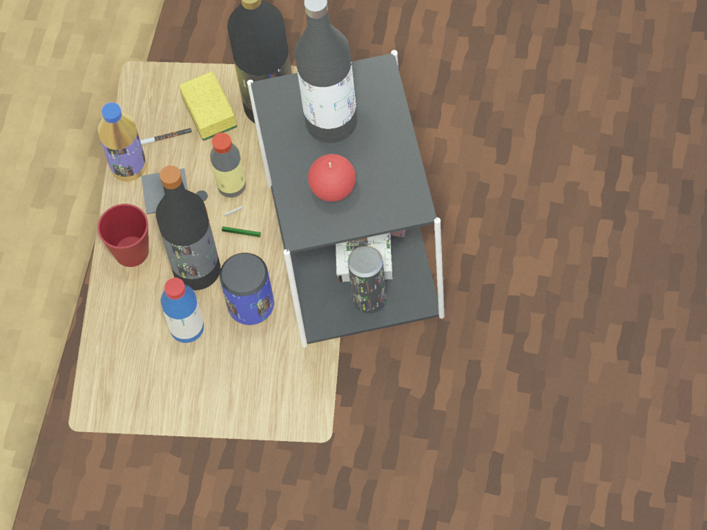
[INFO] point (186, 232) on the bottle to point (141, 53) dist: 1.33 metres
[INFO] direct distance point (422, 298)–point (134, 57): 1.35 metres
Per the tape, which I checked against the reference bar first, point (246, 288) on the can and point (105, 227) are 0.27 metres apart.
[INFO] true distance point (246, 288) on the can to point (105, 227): 0.27 metres
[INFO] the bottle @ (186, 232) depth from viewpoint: 2.97 metres
